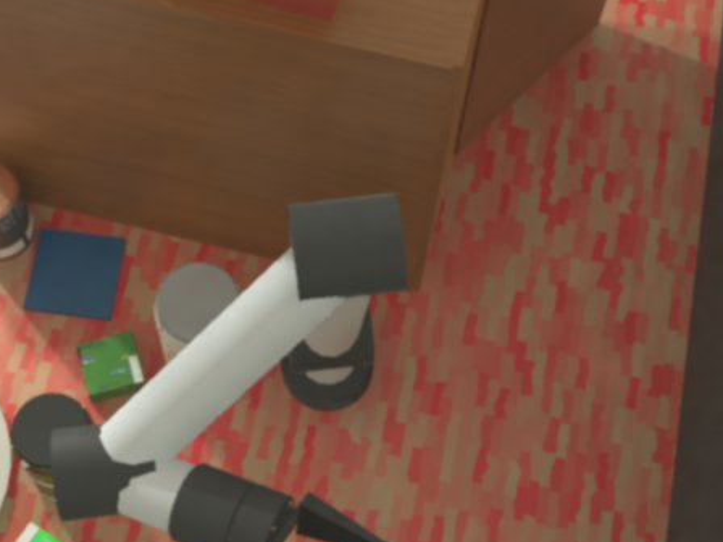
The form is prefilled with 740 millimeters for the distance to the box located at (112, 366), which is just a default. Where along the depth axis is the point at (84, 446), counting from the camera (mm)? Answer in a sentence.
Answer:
The camera is 1171 millimeters from the point at (84, 446).
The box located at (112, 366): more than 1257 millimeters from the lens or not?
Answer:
yes
